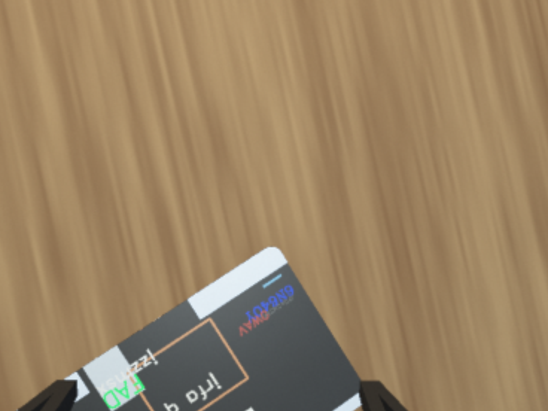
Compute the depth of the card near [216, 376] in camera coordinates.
15.2 centimeters
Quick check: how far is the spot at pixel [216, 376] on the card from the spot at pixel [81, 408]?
3.7 centimeters
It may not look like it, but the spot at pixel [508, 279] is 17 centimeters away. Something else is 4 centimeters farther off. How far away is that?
21 centimeters
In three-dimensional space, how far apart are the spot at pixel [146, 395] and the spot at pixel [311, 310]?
5.3 centimeters
